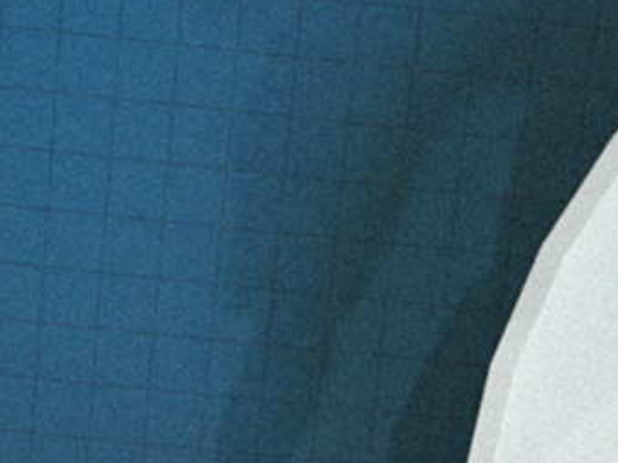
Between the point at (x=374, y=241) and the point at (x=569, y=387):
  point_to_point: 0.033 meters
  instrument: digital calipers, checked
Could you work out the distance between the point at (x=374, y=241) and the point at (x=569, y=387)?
0.033 meters

